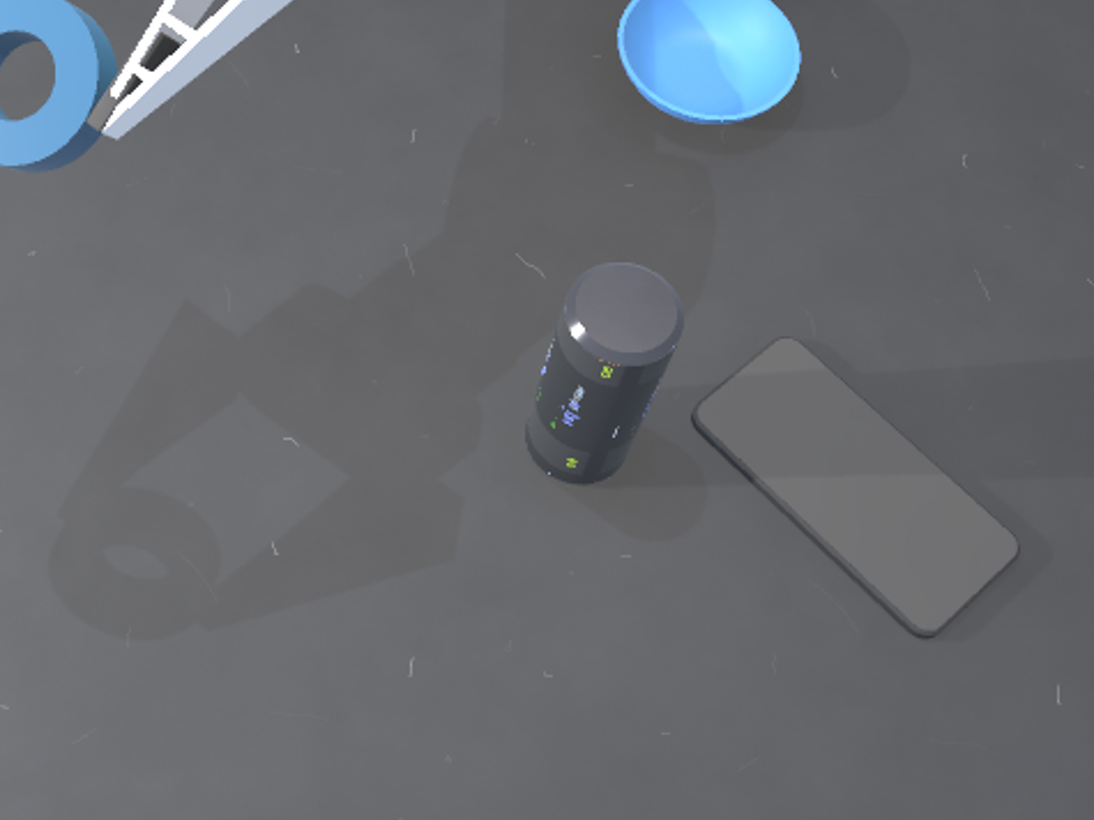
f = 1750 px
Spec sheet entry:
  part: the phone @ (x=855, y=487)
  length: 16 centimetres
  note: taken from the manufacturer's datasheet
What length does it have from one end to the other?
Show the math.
True span = 16.0 cm (your figure)
Answer: 16.0 cm
